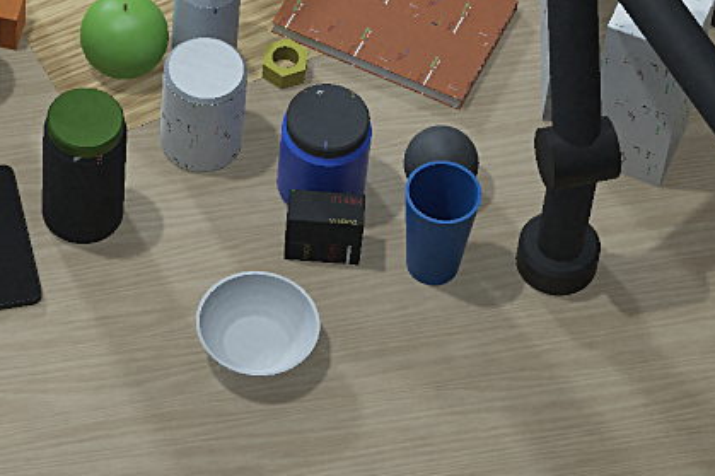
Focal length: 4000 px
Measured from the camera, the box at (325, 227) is 348cm away.
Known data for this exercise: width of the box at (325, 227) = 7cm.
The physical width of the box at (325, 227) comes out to 7cm.
